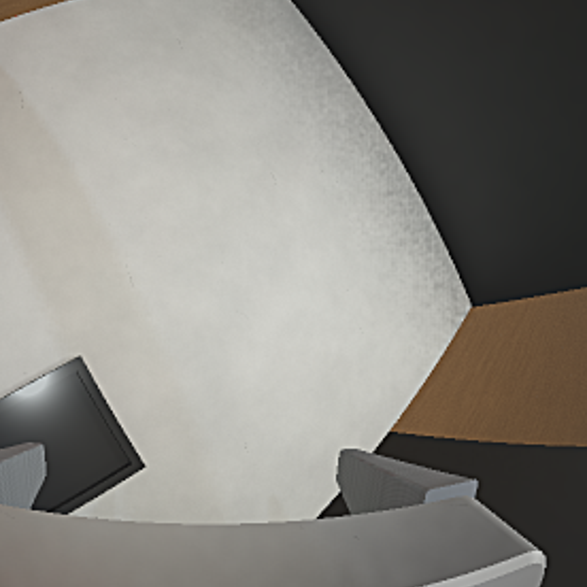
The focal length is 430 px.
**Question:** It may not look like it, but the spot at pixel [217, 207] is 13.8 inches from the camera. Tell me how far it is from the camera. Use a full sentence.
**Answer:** Seen from the camera, the spot at pixel [217, 207] lies at a depth of 13.8 inches.

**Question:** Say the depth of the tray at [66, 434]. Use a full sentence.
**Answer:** The tray at [66, 434] sits 9.9 inches from the camera.

